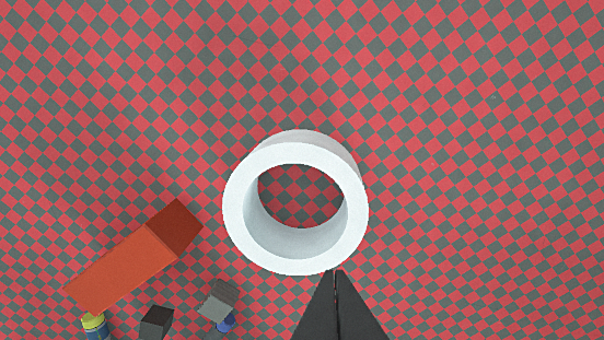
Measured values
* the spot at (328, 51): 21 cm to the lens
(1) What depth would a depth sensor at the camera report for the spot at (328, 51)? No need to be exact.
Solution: 21 cm
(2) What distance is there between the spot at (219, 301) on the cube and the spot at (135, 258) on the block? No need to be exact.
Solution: 8 cm
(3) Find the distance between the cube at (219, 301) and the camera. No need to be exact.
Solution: 26 cm
